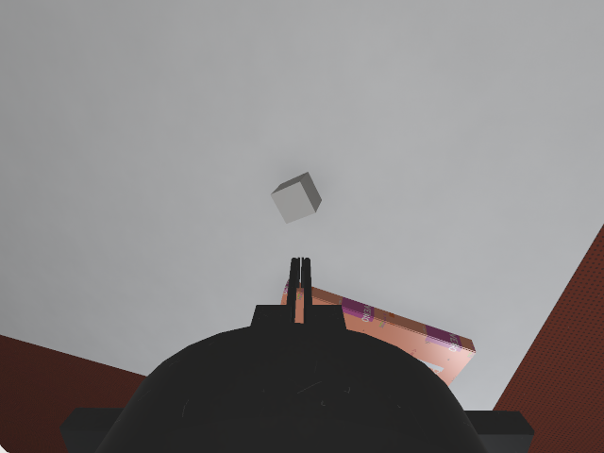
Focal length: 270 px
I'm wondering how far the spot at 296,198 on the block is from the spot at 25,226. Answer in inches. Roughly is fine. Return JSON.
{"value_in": 17}

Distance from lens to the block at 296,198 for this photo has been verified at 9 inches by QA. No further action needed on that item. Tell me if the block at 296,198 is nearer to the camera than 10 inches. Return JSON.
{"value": true}

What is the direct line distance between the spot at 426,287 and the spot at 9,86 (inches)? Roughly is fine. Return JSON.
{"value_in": 19}

